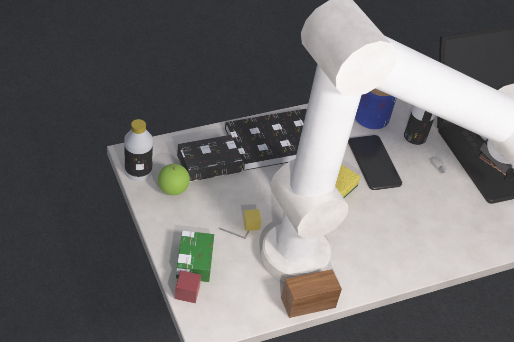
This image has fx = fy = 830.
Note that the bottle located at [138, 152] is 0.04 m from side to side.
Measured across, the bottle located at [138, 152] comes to 0.04 m.
